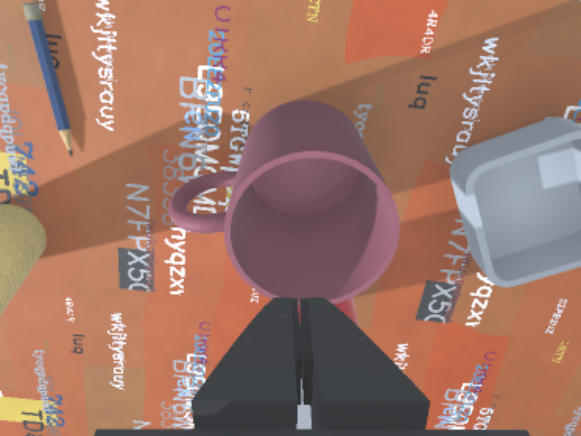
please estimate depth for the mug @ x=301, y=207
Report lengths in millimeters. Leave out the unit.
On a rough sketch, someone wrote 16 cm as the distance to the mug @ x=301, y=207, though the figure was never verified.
330
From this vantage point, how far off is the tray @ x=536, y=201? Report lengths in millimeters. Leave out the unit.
332
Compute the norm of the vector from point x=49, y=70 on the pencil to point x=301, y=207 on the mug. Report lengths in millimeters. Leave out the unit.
183
